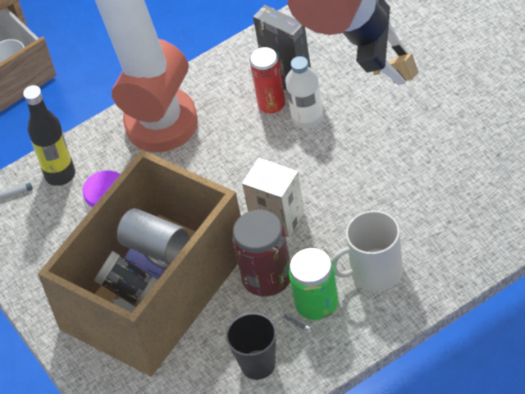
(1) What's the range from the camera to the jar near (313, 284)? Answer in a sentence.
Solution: It's about 9.3 feet away.
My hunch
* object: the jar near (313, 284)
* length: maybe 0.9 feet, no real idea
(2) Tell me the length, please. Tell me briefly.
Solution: 0.4 feet or so.
